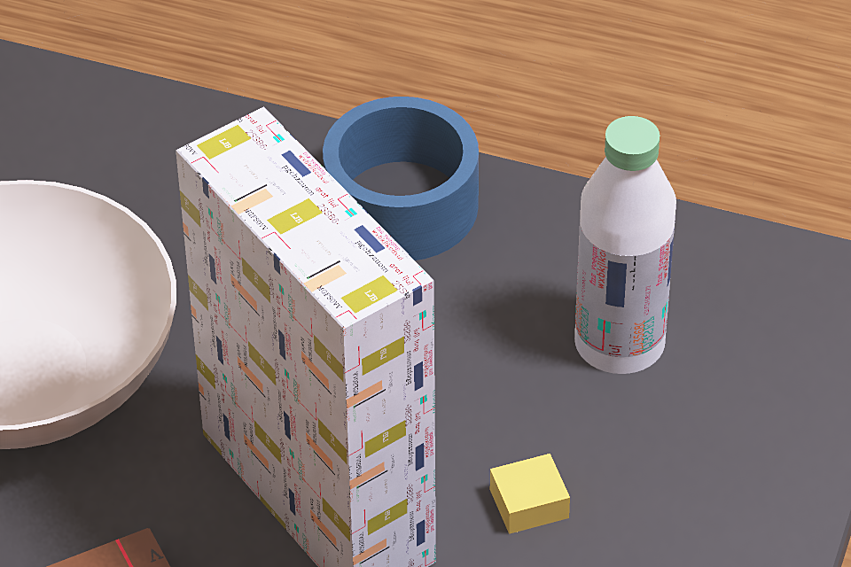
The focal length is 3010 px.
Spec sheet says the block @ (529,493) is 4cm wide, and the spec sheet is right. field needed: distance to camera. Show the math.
Real span = 4.0 cm (given)
Edges: (496, 502), (563, 484)
Span in pixels = sqrt((563 - 496)^2 + (502 - 484)^2) = 69 px
Depth = focal length * real span / span in pixels = 3010 * 4.0 / 69 = 174.5 cm
